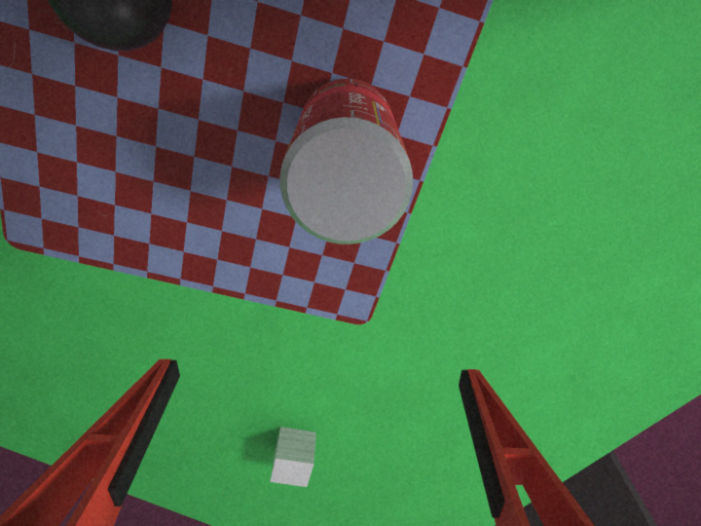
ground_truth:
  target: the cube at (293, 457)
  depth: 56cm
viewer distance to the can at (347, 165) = 26.3cm
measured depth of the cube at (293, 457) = 56cm
